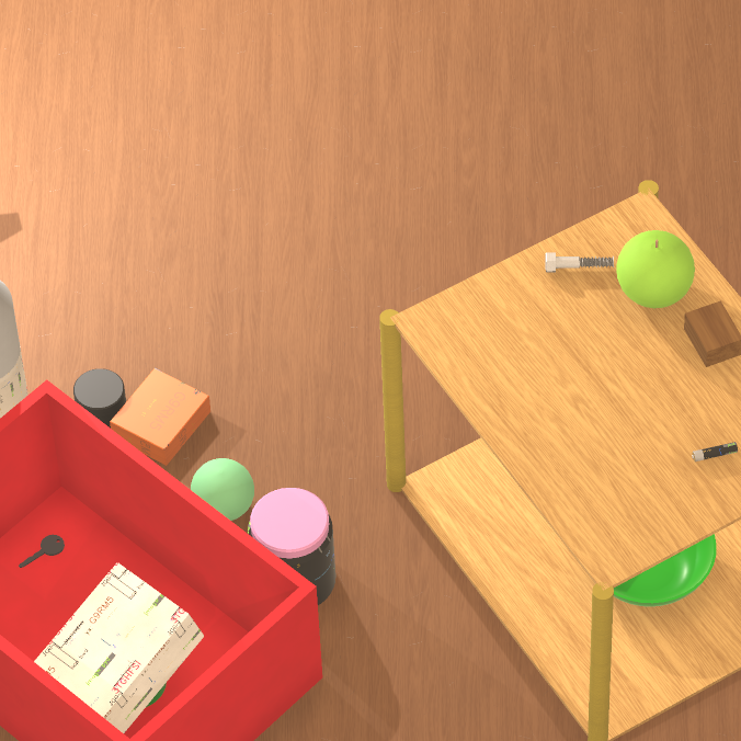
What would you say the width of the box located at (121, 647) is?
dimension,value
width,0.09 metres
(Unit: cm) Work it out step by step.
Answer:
Physical size: about 9.0 cm, as given
Answer: 9.0 cm
